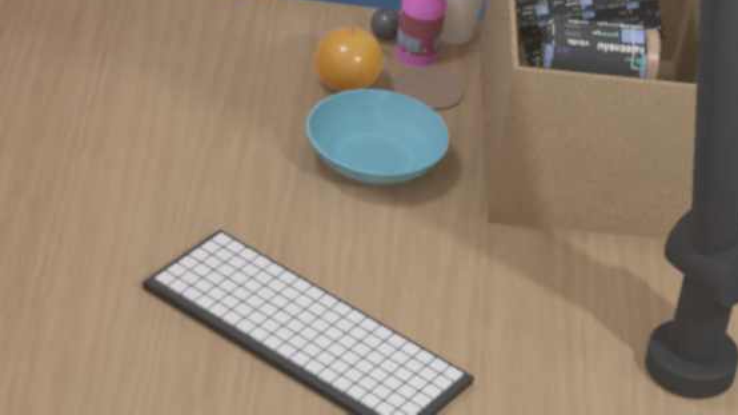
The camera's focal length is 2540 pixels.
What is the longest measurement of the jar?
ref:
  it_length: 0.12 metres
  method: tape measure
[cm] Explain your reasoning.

Physical size ≈ 12.0 cm, as given
Answer: 12.0 cm
